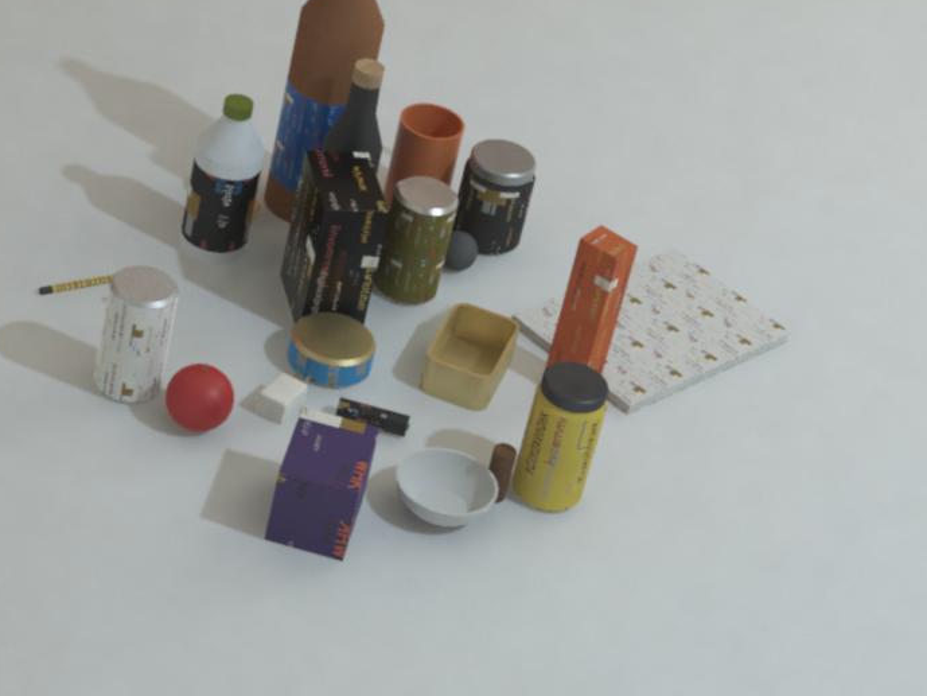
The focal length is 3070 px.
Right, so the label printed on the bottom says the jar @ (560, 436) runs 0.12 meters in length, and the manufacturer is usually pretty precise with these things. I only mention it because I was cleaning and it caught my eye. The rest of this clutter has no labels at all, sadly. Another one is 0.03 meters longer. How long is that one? 0.15 meters
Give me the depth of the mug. 2.65 meters
